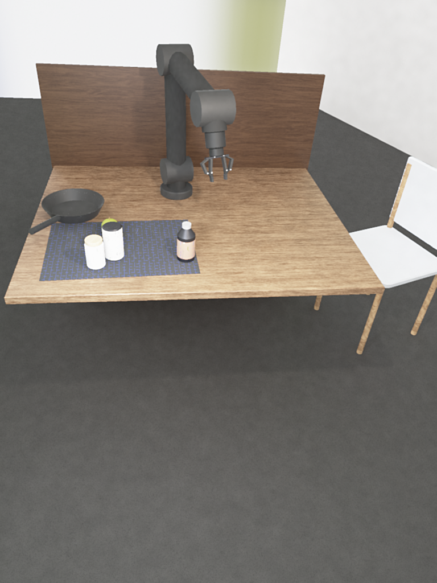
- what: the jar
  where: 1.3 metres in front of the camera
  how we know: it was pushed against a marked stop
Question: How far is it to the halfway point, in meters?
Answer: 0.65 metres.

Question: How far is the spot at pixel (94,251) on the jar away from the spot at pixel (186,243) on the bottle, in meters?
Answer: 0.26 metres.

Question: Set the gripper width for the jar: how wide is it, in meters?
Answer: 0.05 metres.

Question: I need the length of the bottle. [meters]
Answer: 0.13 metres.

